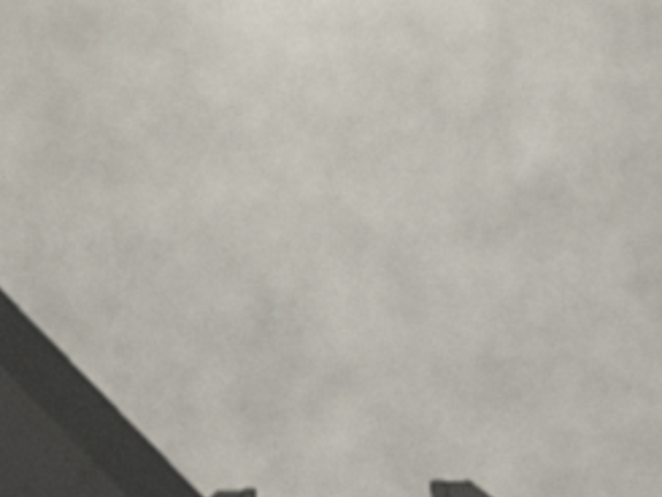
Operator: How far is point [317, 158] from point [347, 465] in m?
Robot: The distance is about 0.208 m.
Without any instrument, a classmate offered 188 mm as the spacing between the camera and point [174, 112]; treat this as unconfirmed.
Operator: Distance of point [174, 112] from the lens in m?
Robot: It's 0.89 m away.
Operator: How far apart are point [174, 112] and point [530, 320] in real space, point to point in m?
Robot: Approximately 0.276 m.
